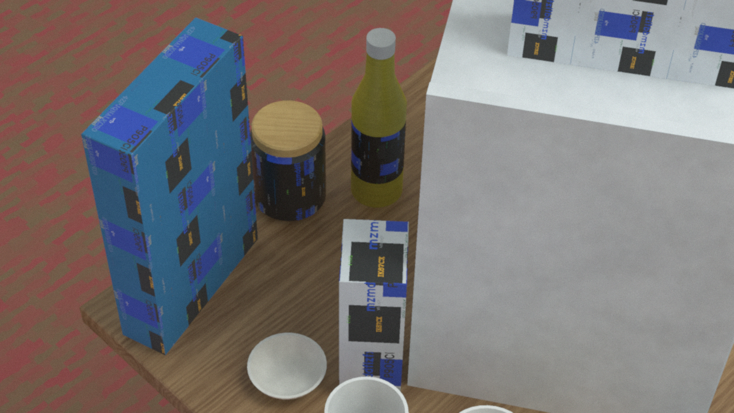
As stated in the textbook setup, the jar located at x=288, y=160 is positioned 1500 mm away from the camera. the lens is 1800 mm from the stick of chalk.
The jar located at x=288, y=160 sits 1500 mm from the camera.
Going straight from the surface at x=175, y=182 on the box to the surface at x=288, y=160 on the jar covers 213 mm.
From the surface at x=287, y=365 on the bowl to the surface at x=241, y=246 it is 163 mm.
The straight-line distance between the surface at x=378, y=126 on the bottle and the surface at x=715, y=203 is 470 mm.
